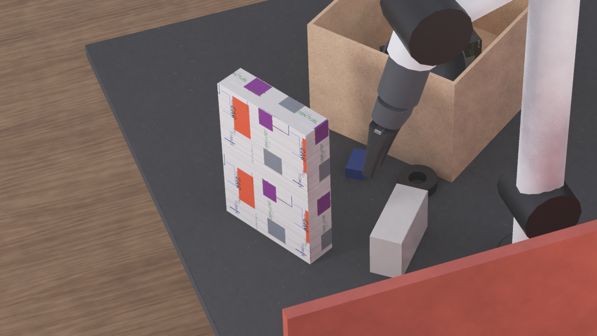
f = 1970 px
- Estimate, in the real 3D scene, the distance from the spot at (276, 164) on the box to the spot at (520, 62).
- About 0.54 m.
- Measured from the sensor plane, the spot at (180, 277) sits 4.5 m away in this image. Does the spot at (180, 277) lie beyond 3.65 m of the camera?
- Yes.
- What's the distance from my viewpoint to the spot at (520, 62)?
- About 3.6 m.
